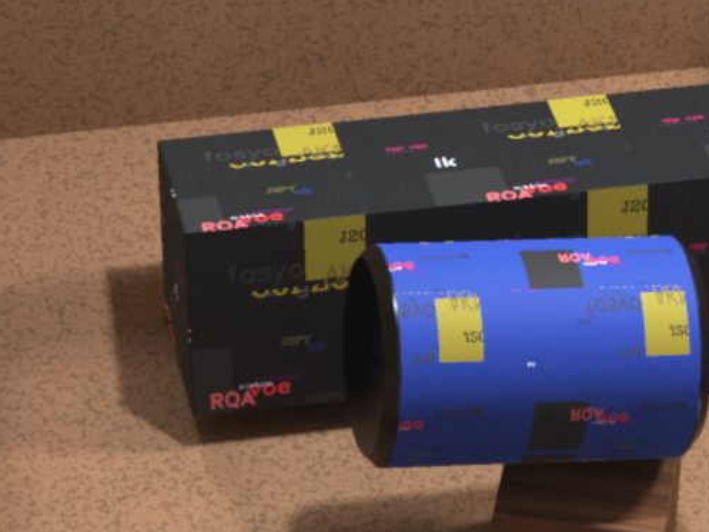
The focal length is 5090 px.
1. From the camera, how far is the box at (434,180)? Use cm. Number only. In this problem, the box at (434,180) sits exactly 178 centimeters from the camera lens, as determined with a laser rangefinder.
178
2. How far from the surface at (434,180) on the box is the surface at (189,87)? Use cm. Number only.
17
